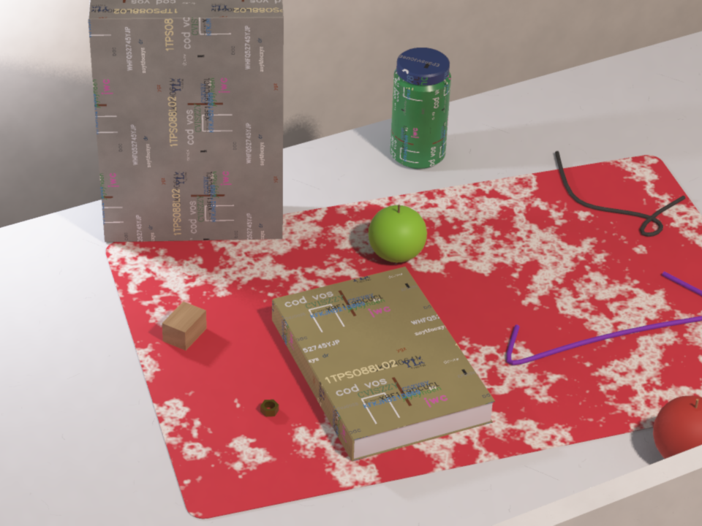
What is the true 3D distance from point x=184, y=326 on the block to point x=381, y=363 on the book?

I get 0.21 metres.

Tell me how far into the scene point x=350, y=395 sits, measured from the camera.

It's roughly 1.83 metres from the lens.

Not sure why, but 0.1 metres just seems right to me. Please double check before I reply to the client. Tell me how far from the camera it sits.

The depth is 1.83 metres.

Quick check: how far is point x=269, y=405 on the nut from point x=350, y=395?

Straight line: 0.09 metres.

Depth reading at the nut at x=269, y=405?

Somewhere near 1.86 metres.

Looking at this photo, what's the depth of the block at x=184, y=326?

That's 1.91 metres.

